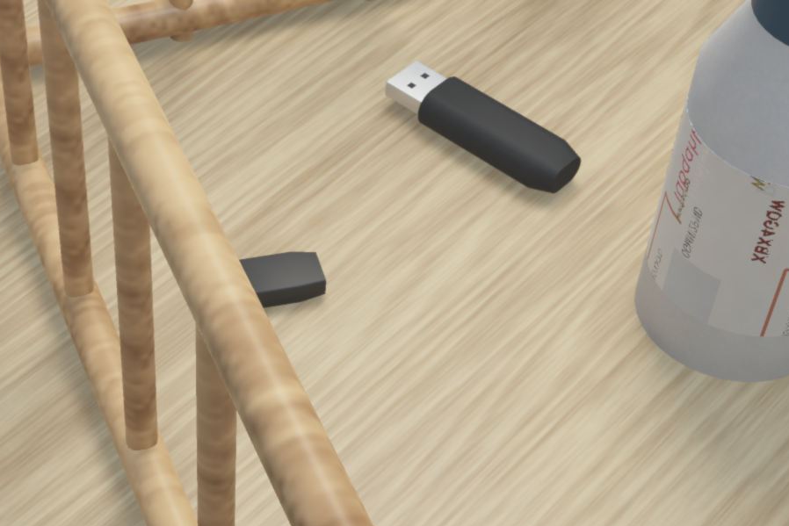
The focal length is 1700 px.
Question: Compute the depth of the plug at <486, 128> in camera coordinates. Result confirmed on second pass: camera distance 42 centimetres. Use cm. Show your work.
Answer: Depth ≈ 42.0 cm (as stated)
No estimate is needed, so the answer is 42.0 cm.
